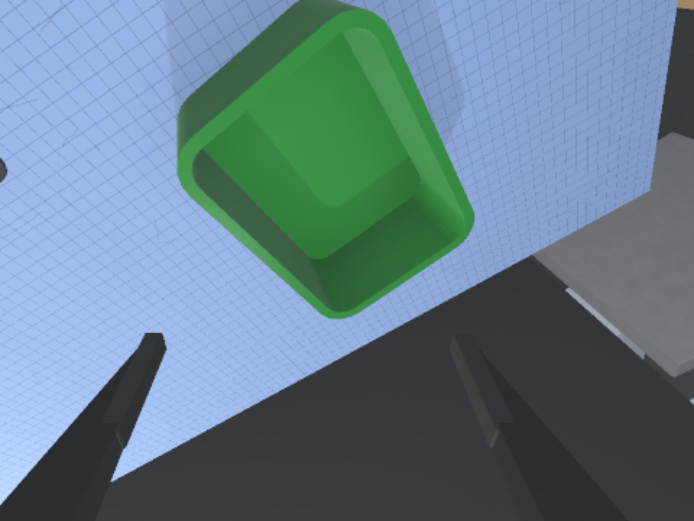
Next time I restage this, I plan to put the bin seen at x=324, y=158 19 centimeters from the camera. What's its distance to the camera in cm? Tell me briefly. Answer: Estimated at 25.1 centimeters.
